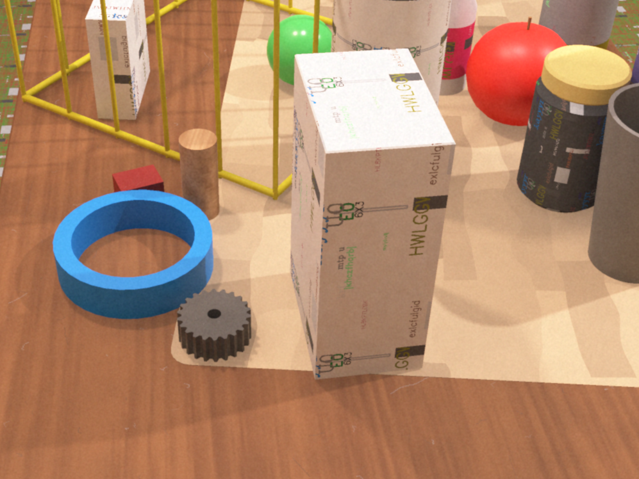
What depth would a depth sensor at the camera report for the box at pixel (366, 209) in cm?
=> 48 cm
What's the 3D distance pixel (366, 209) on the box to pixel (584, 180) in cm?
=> 23.8 cm
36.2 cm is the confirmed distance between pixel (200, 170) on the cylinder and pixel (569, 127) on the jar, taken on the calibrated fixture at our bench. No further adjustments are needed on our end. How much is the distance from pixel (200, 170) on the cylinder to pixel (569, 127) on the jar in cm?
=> 36.2 cm
